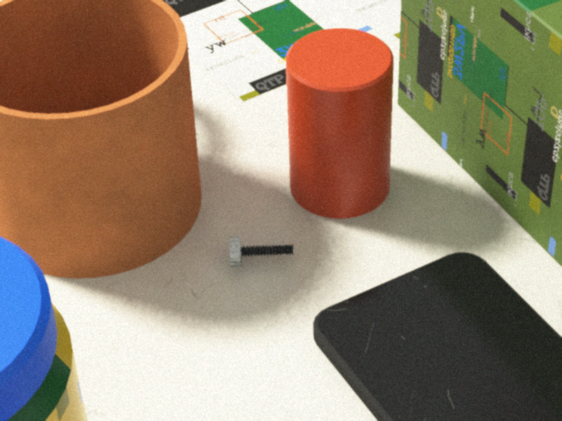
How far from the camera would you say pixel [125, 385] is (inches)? 19
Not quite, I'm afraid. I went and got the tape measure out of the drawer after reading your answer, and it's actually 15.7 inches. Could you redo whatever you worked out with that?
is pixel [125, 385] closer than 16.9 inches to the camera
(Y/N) Y
